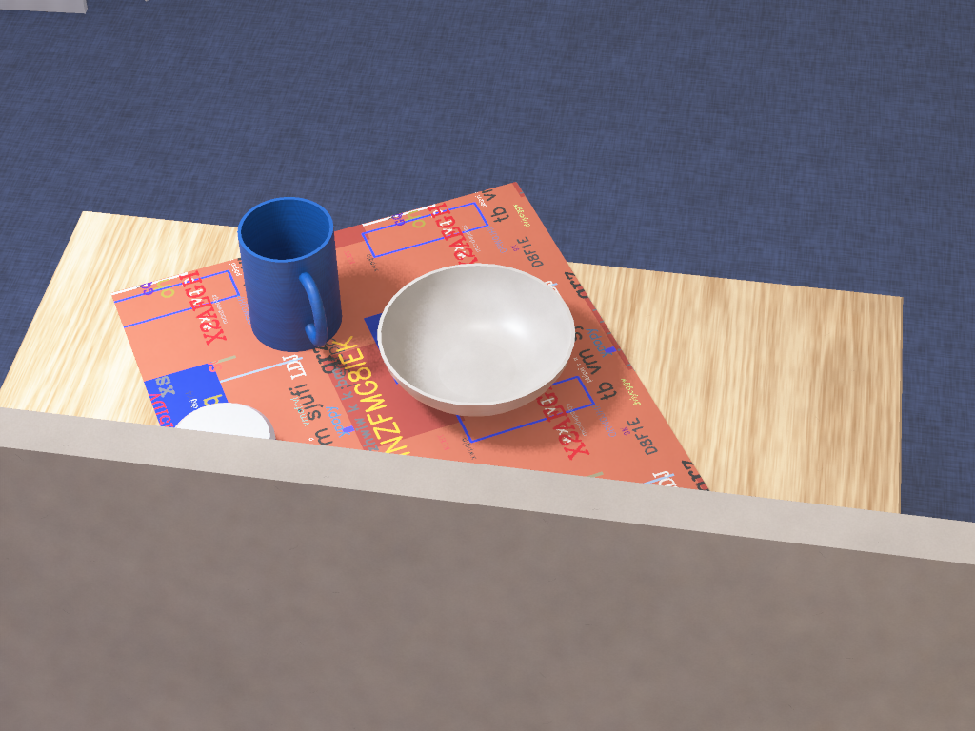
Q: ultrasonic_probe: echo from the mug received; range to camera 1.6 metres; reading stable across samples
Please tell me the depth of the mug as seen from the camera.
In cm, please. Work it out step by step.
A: Depth = 160.0 cm (given)
So the depth is 160.0 cm.
